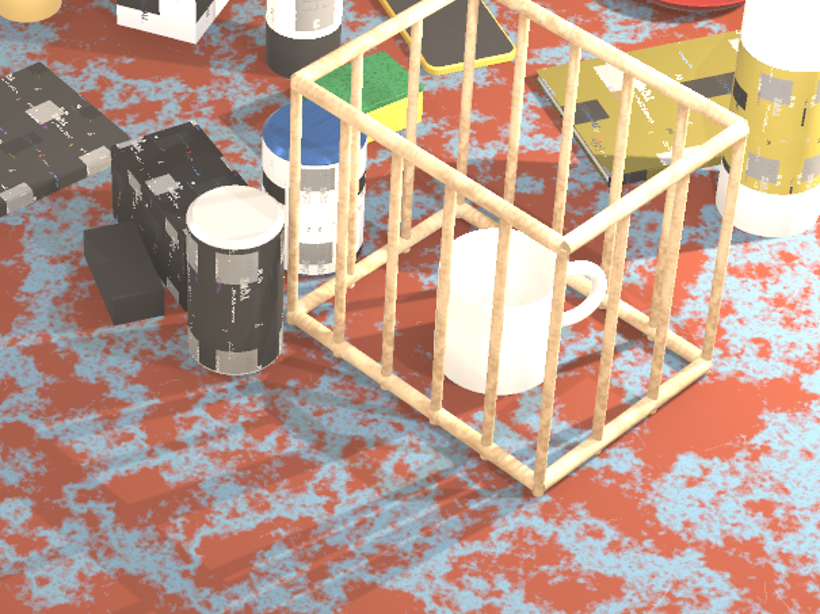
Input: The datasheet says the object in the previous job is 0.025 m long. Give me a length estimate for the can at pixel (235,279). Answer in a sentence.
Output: The span of the can at pixel (235,279) along its longest direction is 0.13 m.
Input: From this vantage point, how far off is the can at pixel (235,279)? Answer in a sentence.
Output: In camera coordinates, the can at pixel (235,279) has a depth of 1.74 m.
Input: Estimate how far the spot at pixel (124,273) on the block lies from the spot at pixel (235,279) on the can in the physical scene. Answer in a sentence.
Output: The straight-line distance between the spot at pixel (235,279) on the can and the spot at pixel (124,273) on the block is 0.13 m.
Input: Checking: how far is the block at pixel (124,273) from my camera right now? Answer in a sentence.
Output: Seen from the camera, the block at pixel (124,273) lies at a depth of 1.85 m.
